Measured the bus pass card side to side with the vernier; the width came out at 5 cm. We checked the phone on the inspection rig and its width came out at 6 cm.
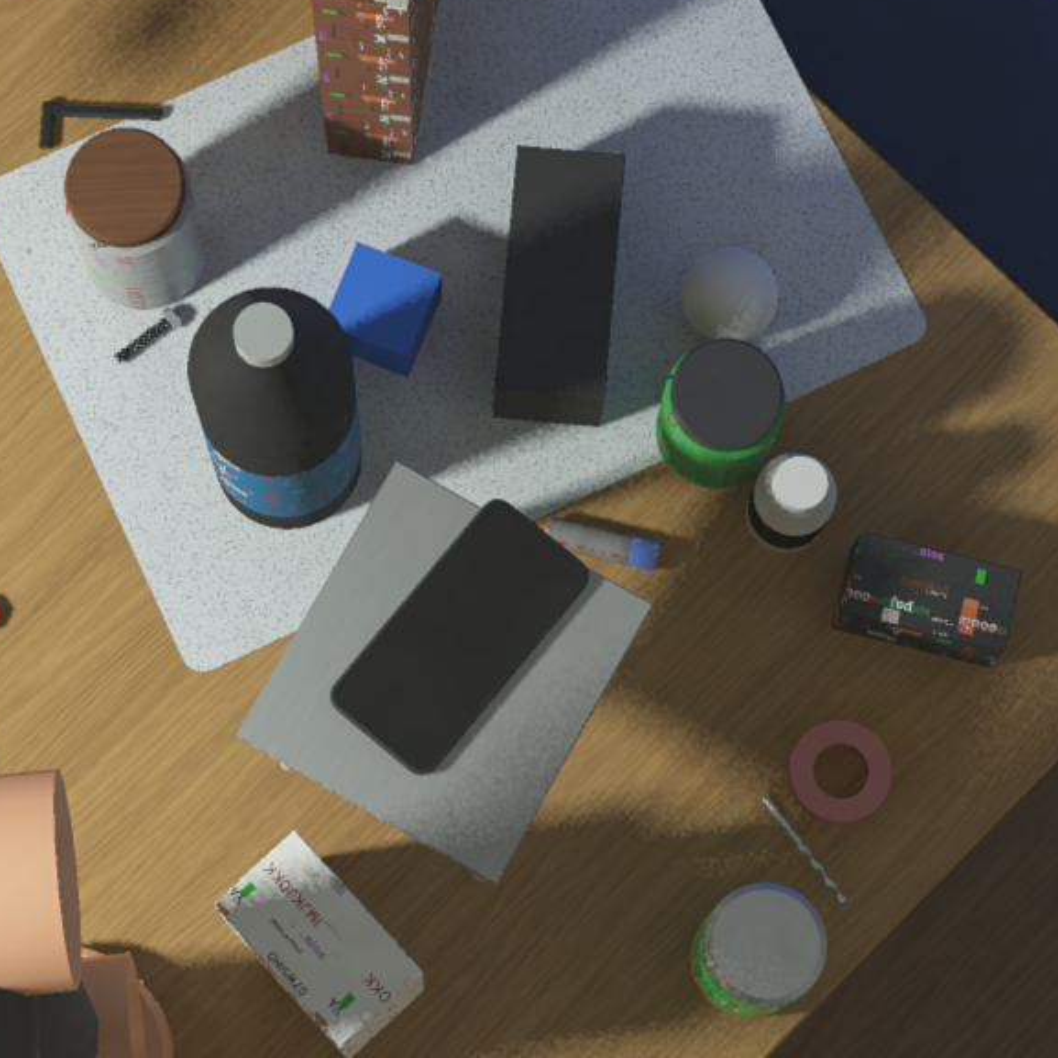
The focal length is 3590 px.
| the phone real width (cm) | 6 |
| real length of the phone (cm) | 13 |
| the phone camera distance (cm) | 168 |
